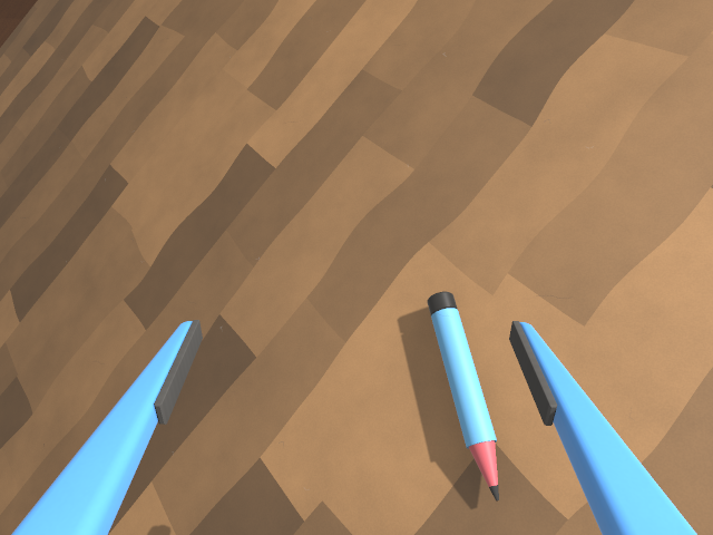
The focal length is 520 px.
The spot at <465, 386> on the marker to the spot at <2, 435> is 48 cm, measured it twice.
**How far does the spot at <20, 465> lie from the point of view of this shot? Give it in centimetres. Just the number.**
49.1

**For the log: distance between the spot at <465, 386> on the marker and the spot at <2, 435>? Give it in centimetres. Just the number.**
48

